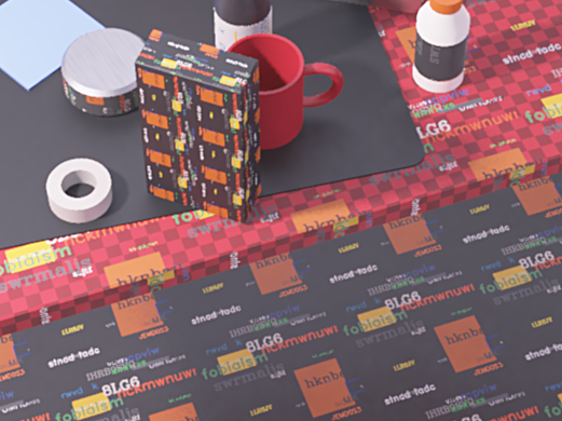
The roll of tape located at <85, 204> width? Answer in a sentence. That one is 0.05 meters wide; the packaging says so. The answer is 0.05 meters.
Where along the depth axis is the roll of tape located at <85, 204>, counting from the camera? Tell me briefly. 1.28 meters from the camera.
